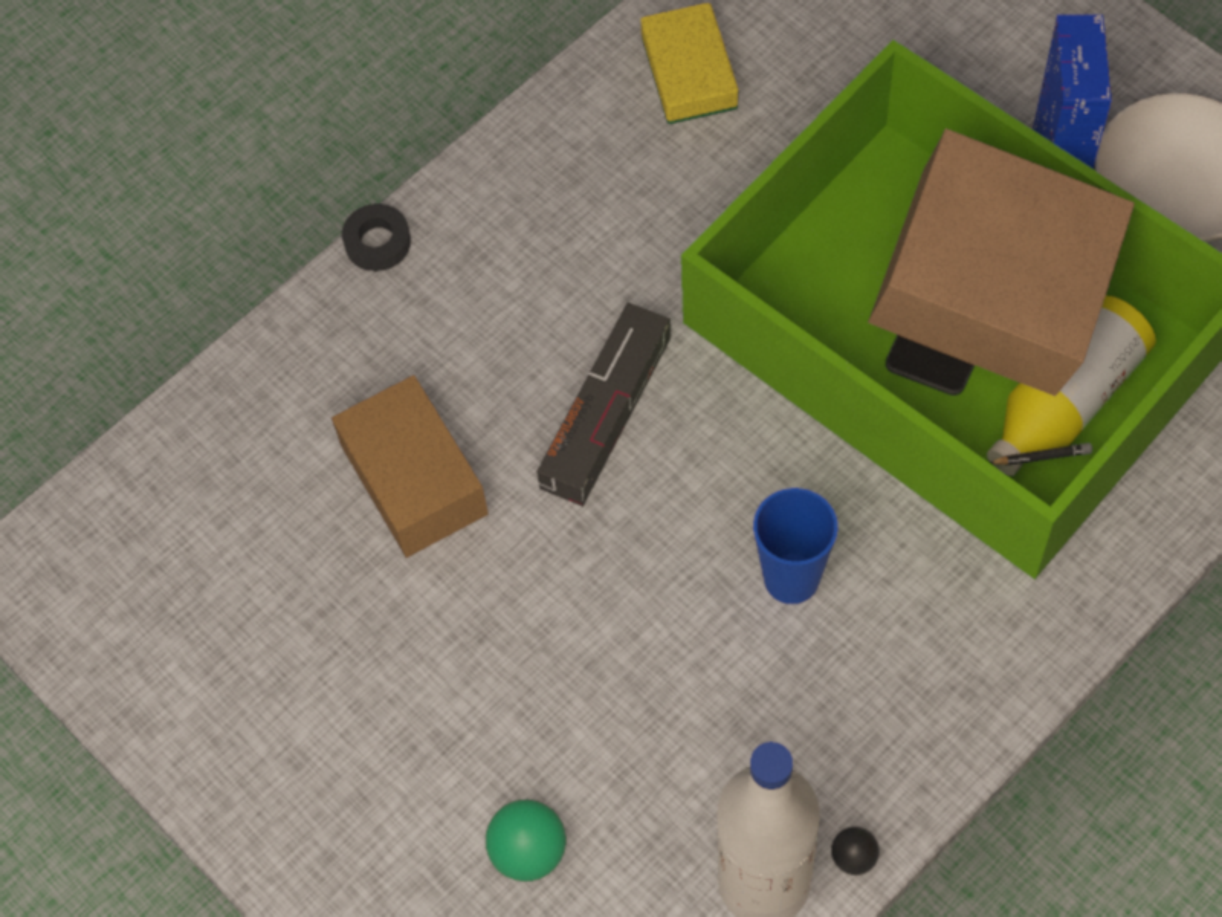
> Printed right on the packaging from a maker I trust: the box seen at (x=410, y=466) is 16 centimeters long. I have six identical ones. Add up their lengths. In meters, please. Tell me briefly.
That would be 0.96 metres.
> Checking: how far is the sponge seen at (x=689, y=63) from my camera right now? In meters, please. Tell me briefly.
The distance from the camera to the sponge seen at (x=689, y=63) is 2.48 metres.
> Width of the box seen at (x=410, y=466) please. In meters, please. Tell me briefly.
The width across the box seen at (x=410, y=466) works out to 0.1 metres.
